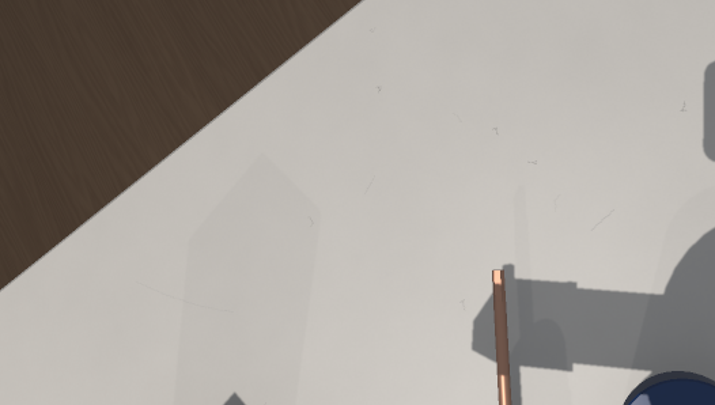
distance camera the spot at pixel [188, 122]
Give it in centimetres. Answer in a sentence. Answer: The camera sees the spot at pixel [188, 122] at a depth of 106.7cm.
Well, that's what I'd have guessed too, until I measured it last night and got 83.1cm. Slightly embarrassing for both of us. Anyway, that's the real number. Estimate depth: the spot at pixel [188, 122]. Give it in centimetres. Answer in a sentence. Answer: The range from the camera to the spot at pixel [188, 122] is 83.1cm.
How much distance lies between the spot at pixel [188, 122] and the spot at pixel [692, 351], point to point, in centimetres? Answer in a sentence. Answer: Taking depth into account, the spot at pixel [188, 122] and the spot at pixel [692, 351] are 73.4cm apart.
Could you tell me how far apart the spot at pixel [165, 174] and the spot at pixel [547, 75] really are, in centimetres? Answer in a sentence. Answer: As the crow flies, the spot at pixel [165, 174] to the spot at pixel [547, 75] is 11.6cm.
